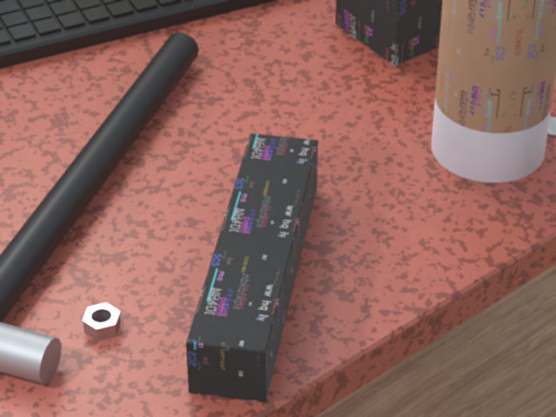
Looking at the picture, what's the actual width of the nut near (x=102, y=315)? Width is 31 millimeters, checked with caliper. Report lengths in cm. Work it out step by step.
Real size = 3.1 cm (given)
Answer: 3.1 cm
